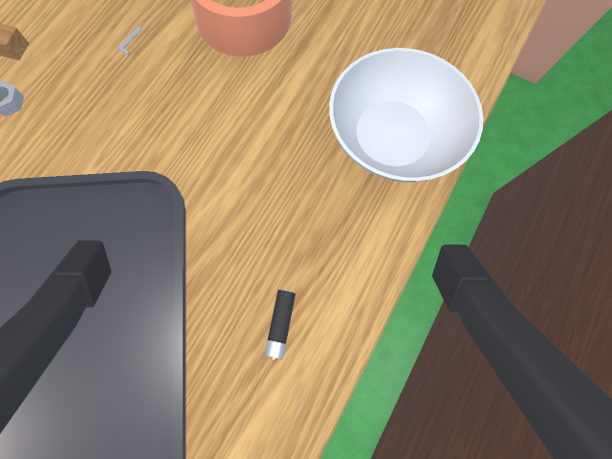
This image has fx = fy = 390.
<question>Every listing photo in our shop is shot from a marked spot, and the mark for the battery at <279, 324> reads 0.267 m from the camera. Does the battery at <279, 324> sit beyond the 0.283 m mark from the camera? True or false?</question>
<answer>false</answer>
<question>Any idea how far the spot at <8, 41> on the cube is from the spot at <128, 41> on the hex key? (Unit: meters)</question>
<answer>about 0.097 m</answer>
